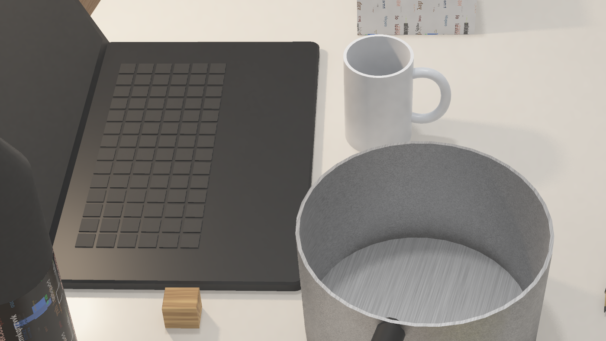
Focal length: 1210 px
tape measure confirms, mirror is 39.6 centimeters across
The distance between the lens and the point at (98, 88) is 124.5 centimeters.
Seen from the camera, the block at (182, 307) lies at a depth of 100.7 centimeters.
